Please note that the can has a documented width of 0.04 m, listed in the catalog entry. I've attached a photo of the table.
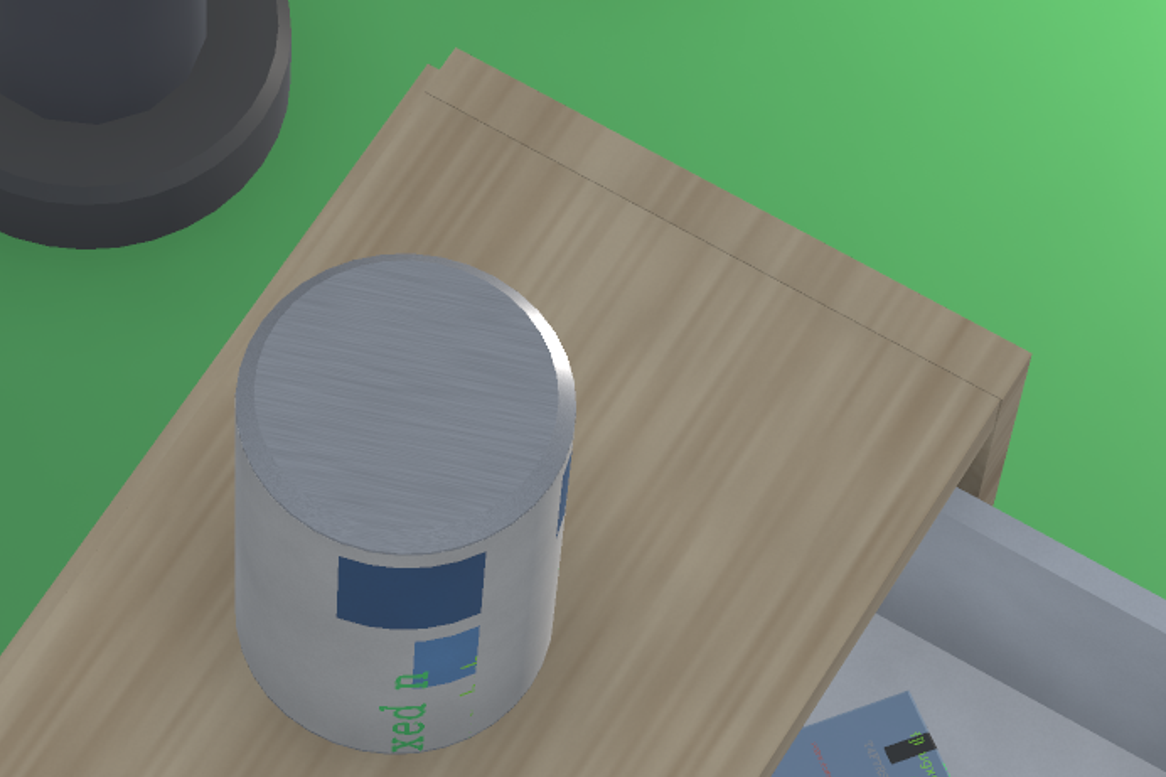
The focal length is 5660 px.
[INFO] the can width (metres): 0.04
